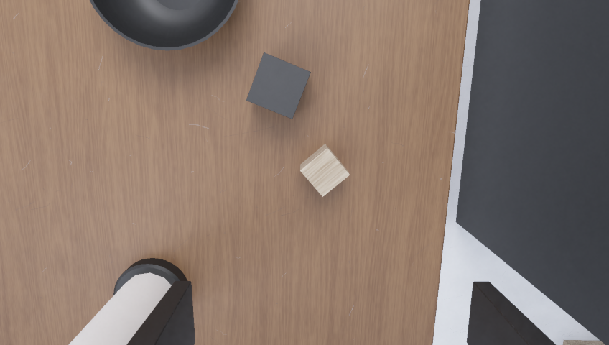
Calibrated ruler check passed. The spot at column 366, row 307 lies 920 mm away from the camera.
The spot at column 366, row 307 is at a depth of 920 mm.
